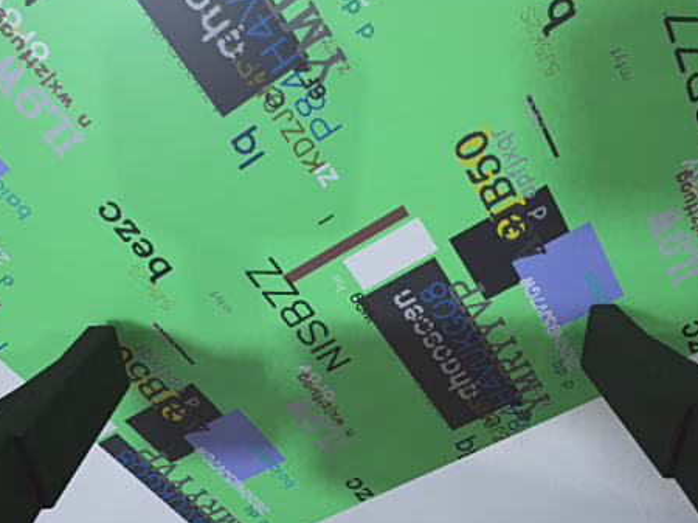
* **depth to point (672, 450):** 7.8 centimetres.
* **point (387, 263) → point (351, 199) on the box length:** 1.5 centimetres.
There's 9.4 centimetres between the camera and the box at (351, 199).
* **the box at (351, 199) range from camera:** 9.4 centimetres.
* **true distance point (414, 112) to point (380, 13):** 1.7 centimetres.
